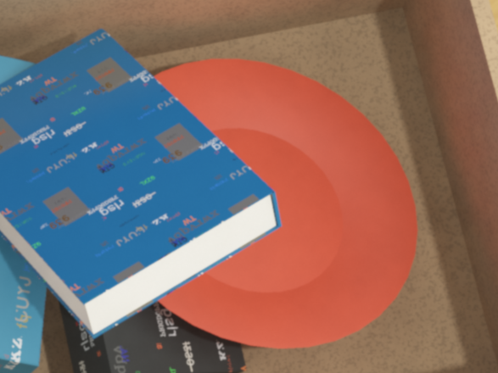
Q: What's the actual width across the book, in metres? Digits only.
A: 0.13
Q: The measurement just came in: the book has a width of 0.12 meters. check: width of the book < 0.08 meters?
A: No.
